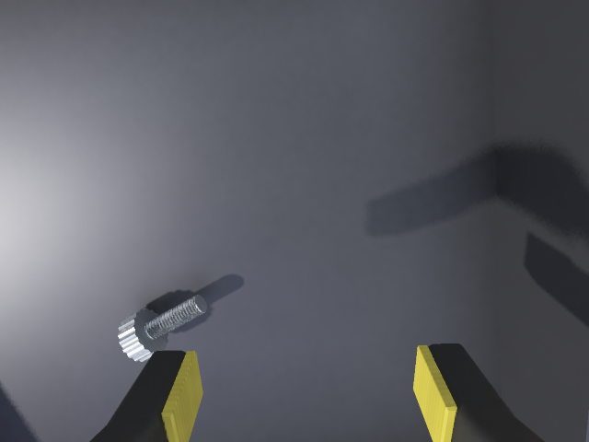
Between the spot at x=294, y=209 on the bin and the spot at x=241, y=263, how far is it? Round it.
The Euclidean distance from the spot at x=294, y=209 on the bin to the spot at x=241, y=263 measures 3 centimetres.

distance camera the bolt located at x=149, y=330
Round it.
Measured from the camera, the bolt located at x=149, y=330 is 14 centimetres away.

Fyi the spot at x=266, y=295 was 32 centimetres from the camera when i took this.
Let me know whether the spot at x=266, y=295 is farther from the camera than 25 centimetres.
Yes

